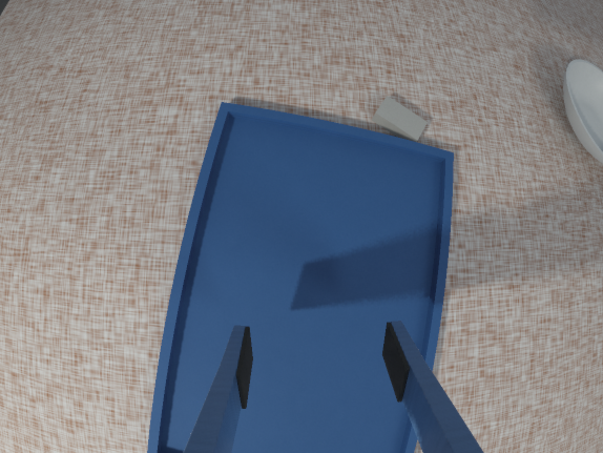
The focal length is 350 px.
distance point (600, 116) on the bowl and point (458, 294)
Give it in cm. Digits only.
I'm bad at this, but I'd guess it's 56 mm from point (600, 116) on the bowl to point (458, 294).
27.3

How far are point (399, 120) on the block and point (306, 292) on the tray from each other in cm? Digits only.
12.9

